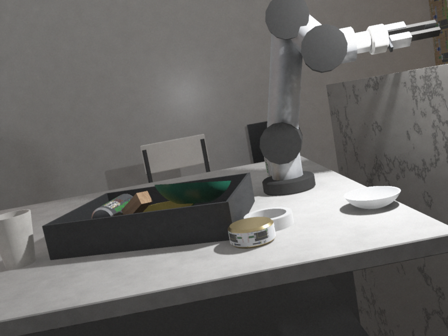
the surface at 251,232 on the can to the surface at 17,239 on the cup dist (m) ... 0.489
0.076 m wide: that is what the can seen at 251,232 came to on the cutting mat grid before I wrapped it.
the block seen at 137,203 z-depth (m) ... 0.881
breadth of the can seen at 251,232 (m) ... 0.076
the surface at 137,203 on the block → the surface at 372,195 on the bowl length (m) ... 0.462
